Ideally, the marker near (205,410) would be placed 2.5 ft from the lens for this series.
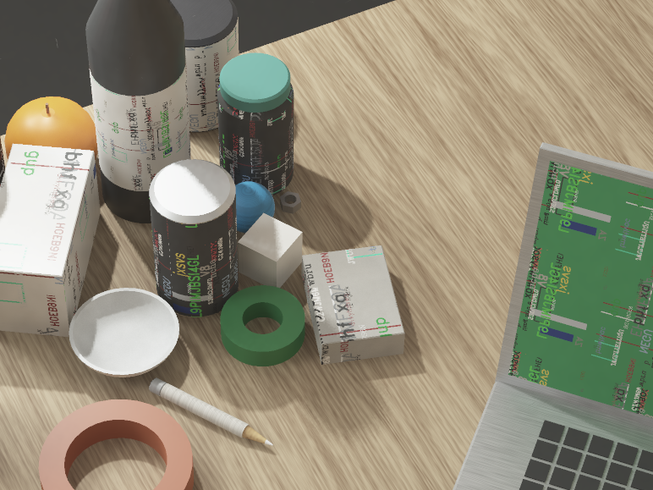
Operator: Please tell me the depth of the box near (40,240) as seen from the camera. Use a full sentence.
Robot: The distance from the camera to the box near (40,240) is 5.1 ft.
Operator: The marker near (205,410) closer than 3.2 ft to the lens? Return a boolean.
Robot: false
